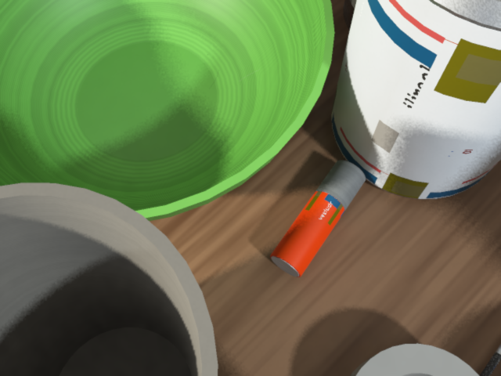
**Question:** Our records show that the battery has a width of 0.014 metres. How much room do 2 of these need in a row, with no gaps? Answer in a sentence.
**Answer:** That would be 0.028 metres.

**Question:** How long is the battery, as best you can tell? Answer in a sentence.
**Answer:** The longest visible dimension of the battery is 0.054 metres.

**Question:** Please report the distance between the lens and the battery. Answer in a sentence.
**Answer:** The distance from the camera to the battery is 0.214 metres.

